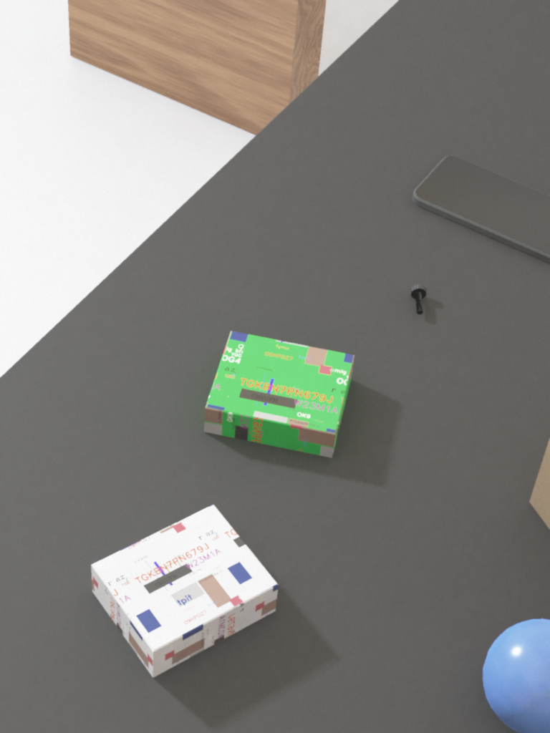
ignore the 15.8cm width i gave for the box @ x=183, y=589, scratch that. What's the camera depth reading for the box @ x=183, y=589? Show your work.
True span ~ 9.2 cm
Opposite edges: (115, 624), (250, 551)
Span in pixels = sqrt((250 - 115)**2 + (624 - 551)**2) = 153 px
Focal length ~ 1420 px
Depth = focal length * true span / span in pixels = 1420 * 9.2 / 153 = 85.4 cm
